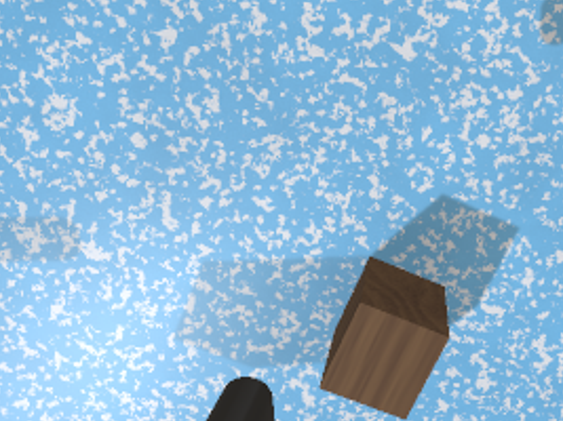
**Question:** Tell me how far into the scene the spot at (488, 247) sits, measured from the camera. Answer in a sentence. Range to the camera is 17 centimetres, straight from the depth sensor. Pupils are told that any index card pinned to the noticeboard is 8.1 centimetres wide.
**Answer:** The distance from the camera to the spot at (488, 247) is 17 centimetres.

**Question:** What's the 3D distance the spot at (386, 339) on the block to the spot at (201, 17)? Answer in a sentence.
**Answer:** Between the spot at (386, 339) on the block and the spot at (201, 17), the distance is 11.2 centimetres.

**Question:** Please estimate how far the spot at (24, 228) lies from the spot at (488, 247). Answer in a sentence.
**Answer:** Taking depth into account, the spot at (24, 228) and the spot at (488, 247) are 15.5 centimetres apart.

